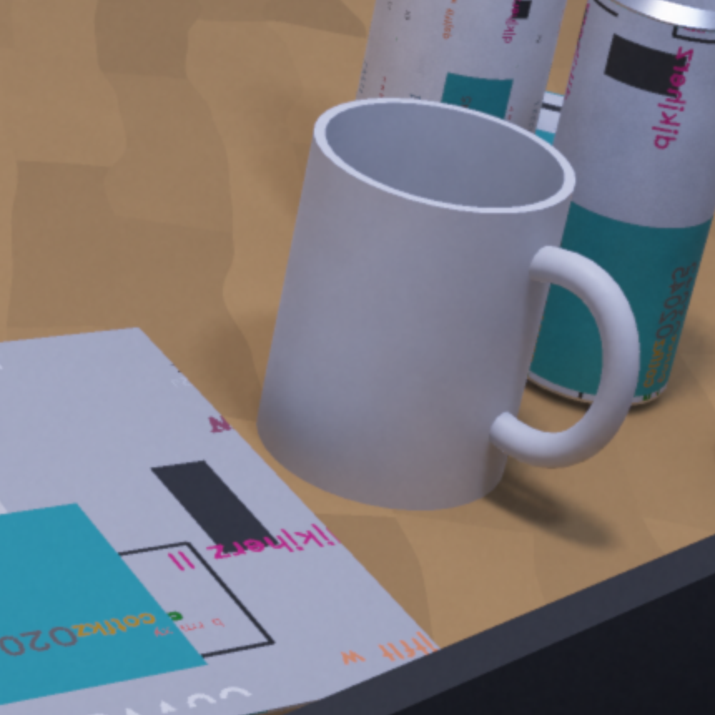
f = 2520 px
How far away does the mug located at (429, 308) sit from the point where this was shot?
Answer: The camera is 67.8 cm from the mug located at (429, 308).
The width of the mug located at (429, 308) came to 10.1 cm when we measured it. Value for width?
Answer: 10.1 cm wide.
